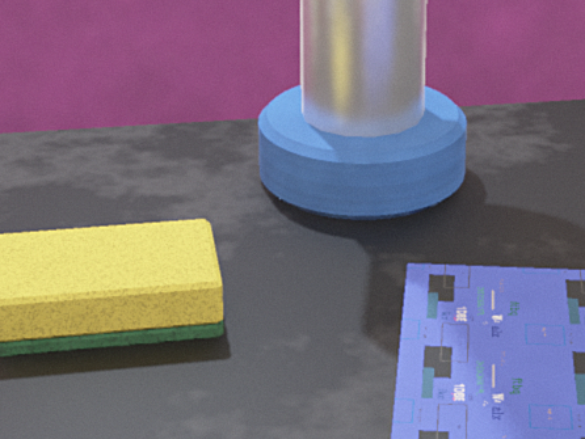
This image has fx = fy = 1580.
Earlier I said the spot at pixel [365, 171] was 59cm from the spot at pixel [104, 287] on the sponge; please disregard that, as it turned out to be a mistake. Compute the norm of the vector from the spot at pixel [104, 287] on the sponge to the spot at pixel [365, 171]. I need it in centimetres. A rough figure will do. approx 15cm
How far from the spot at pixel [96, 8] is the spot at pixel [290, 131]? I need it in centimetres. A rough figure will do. roughly 29cm
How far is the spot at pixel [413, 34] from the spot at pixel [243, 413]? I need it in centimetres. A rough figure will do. ~22cm
